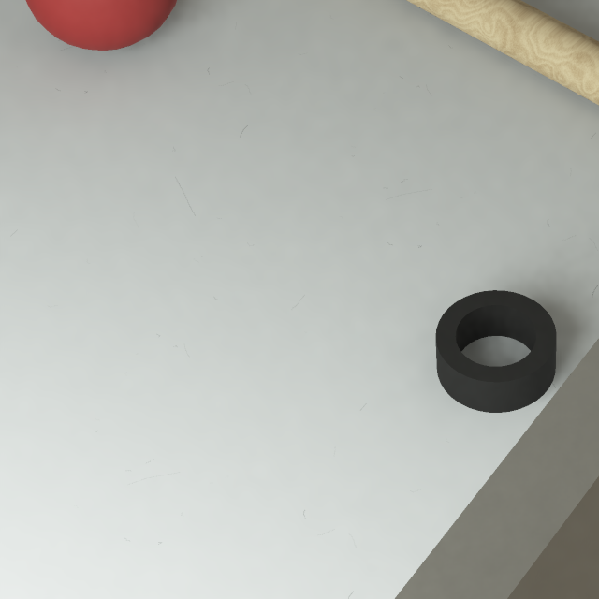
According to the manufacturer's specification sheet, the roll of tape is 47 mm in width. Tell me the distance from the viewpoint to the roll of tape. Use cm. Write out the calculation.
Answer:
Real span = 4.7 cm (as stated)
Endpoints: (436, 351), (555, 351)
Apparent span = 555 − 436 = 119 px
Focal length ≈ 2350 px
Depth = focal length × real span ÷ apparent span = 2350 × 4.7 ÷ 119 = 92.8 cm
